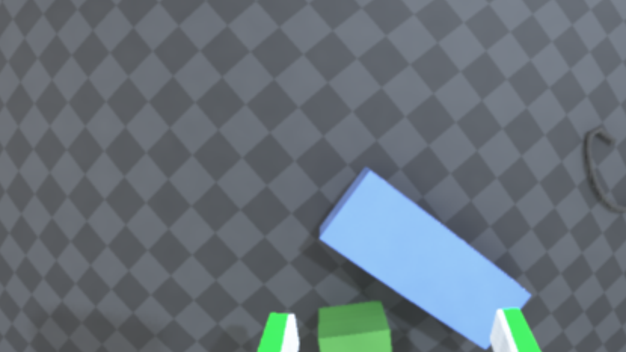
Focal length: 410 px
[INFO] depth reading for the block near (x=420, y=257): 156 mm
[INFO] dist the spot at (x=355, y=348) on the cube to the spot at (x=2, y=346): 216 mm
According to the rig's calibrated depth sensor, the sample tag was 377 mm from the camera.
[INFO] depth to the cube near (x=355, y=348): 150 mm
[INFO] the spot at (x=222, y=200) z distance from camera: 173 mm
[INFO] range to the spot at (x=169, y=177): 173 mm
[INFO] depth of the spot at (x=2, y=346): 189 mm
